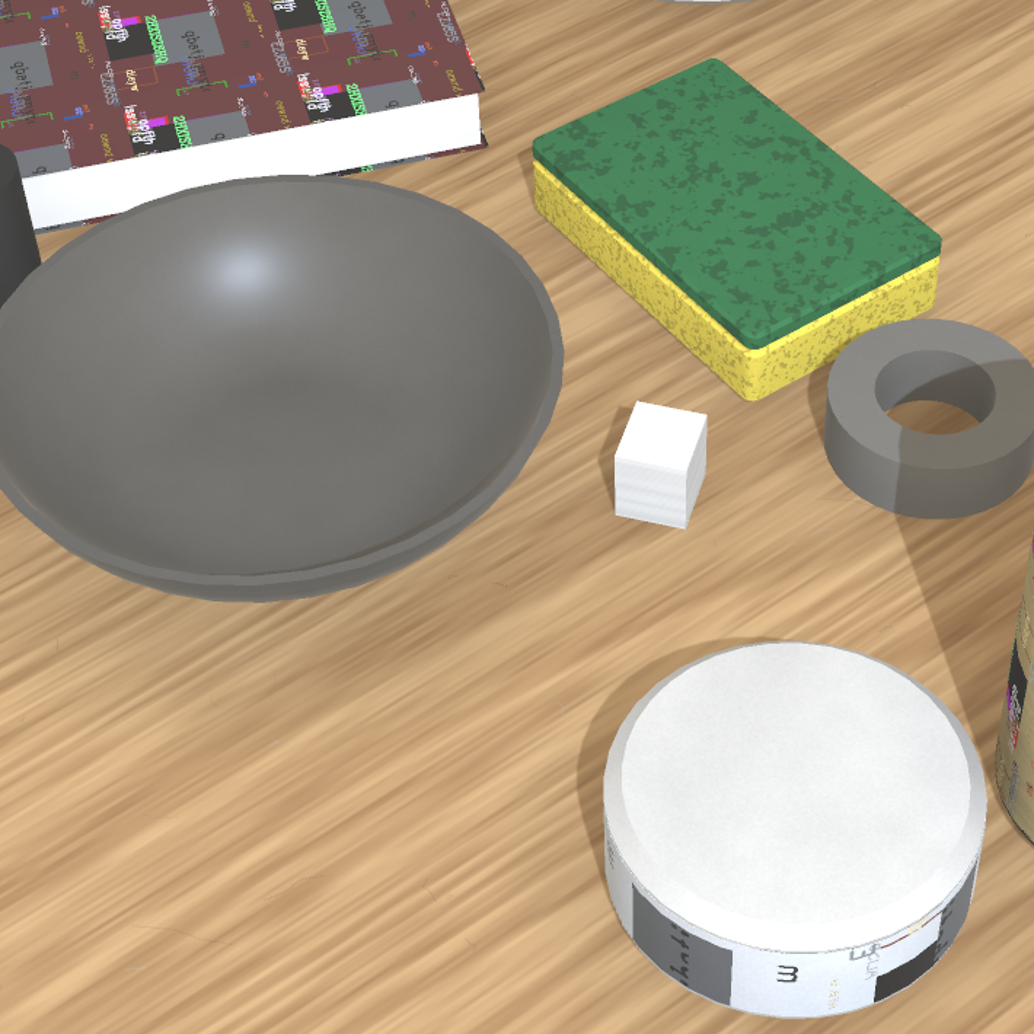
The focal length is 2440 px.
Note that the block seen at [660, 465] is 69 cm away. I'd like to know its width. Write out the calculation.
Depth ≈ 69.0 cm (your figure)
Endpoints: (615, 455), (703, 473)
Size in pixels = √((703 − 615)² + (473 − 455)²) = 90 px
True size = depth × size in pixels / focal length = 69.0 × 90 / 2440 = 2.5 cm
